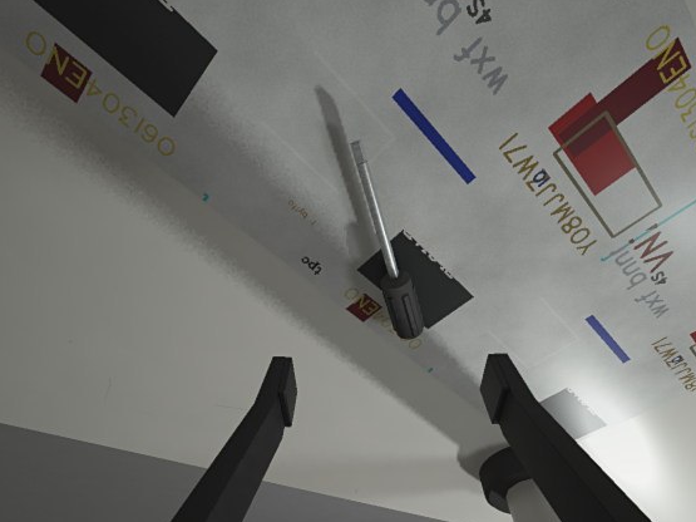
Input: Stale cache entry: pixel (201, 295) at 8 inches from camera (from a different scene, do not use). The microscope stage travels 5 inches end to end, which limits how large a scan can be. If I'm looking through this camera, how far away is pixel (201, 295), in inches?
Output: Pixel (201, 295) sits about 9 inches away.
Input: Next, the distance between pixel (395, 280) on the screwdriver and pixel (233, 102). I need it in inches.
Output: It comes to 5 inches.
